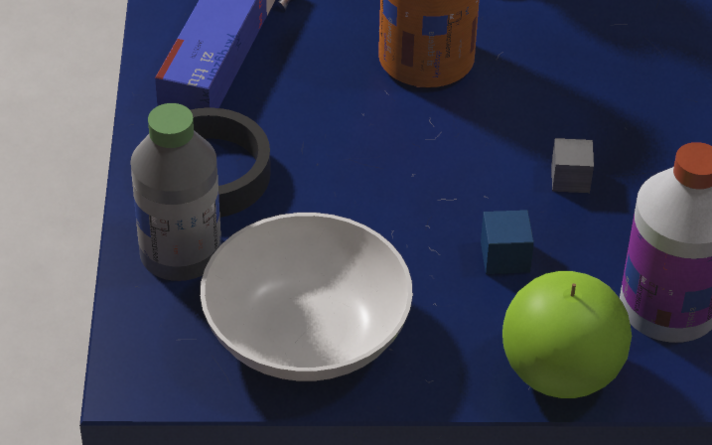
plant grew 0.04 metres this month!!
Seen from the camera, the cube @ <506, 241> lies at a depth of 1.3 metres.
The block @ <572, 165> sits 1.36 metres from the camera.
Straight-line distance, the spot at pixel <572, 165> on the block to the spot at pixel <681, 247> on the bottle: 0.17 metres.
